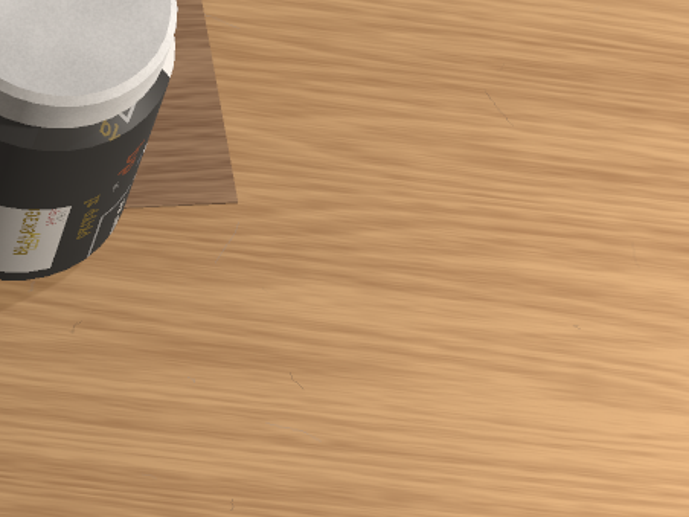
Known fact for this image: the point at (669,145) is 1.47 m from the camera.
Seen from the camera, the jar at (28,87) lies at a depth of 1.31 m.
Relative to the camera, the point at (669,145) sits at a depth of 1.47 m.
